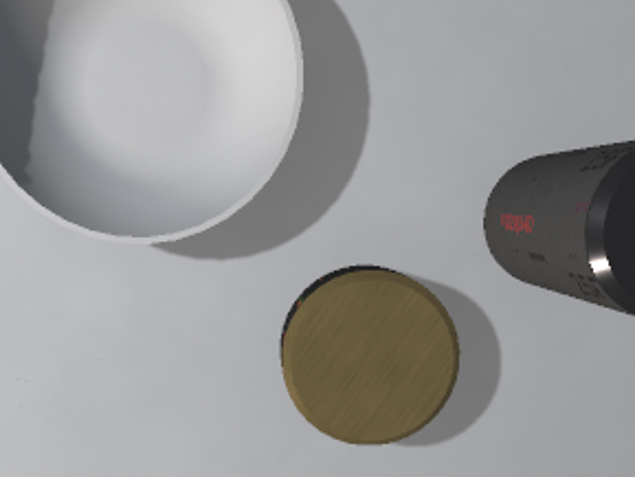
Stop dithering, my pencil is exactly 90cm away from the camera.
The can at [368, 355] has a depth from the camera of 33.2cm.
